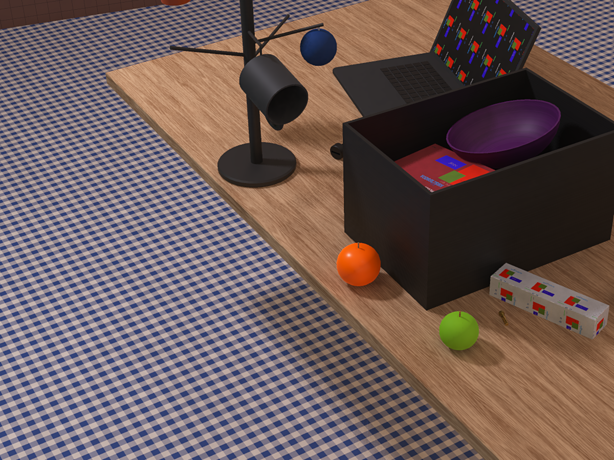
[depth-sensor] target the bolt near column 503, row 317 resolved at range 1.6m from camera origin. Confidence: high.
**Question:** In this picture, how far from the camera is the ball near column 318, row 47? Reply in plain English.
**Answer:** The camera is 1.8m from the ball near column 318, row 47.

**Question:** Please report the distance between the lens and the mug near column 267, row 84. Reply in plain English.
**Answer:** That's 1.69m.

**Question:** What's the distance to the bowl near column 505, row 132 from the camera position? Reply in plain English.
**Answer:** The depth is 1.77m.

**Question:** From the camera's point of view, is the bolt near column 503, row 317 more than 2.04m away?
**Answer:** no

